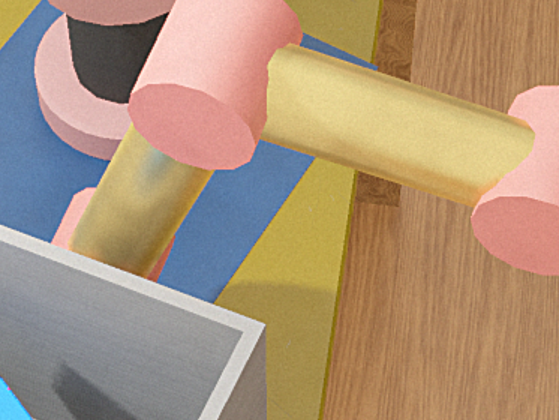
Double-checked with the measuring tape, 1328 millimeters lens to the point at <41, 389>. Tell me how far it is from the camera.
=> 1328 millimeters
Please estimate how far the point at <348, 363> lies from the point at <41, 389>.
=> approx. 1126 millimeters
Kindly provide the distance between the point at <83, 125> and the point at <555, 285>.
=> approx. 1136 millimeters
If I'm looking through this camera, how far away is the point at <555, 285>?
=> approx. 2487 millimeters
